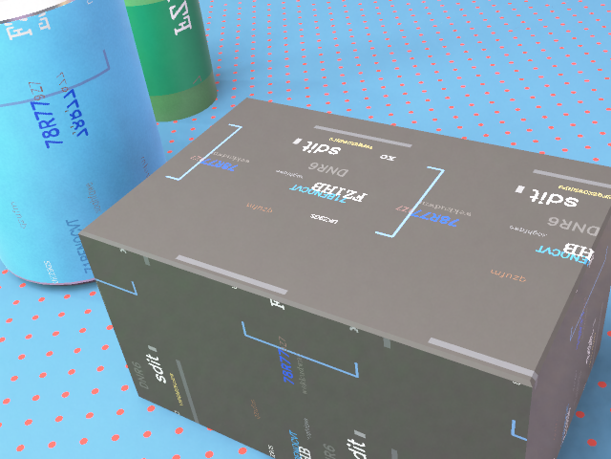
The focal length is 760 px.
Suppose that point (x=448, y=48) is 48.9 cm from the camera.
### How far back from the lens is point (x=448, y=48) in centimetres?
48.9 cm

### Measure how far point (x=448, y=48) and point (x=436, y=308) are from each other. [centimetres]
33.4 cm

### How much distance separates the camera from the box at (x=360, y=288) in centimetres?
19.9 cm

